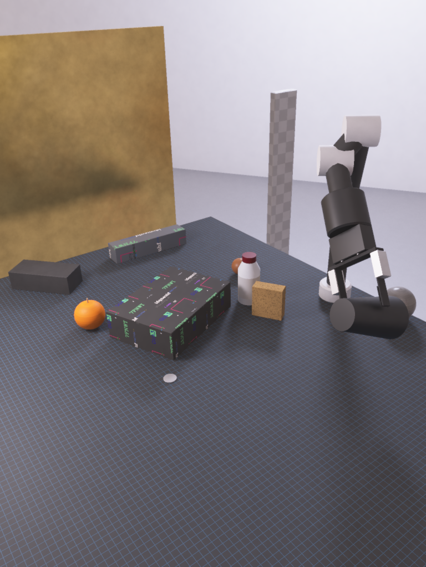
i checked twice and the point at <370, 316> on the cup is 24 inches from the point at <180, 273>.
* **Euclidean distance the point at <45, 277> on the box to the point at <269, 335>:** 26.9 inches.
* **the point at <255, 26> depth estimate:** 200.6 inches.
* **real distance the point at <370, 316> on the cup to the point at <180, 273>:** 24 inches.
